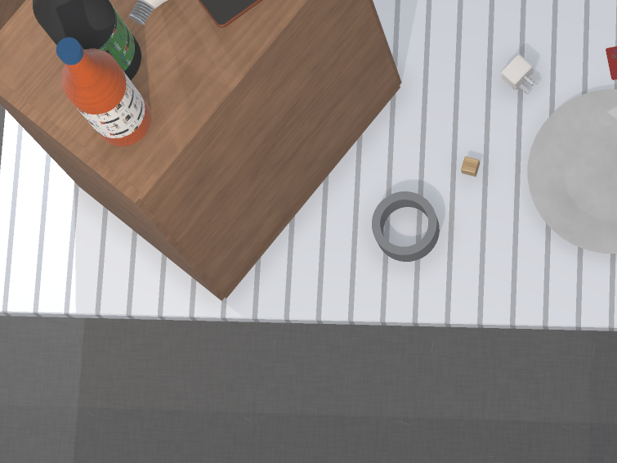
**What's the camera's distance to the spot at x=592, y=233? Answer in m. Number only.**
3.58

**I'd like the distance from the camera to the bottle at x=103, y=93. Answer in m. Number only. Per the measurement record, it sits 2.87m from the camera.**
2.87

